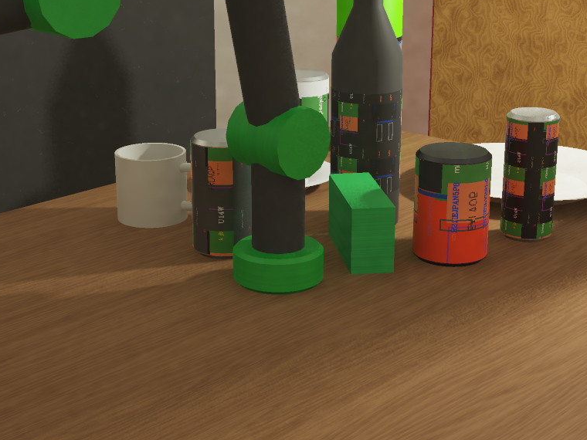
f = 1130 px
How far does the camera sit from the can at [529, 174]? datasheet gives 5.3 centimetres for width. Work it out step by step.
Physical size ≈ 5.3 cm (from the question)
Edges: (504, 173), (555, 176)
Size in pixels = √((555 - 504)² + (176 - 173)²) = 51 px
Depth = focal length · physical size / size in pixels = 1130 · 5.3 / 51 = 117.4 cm
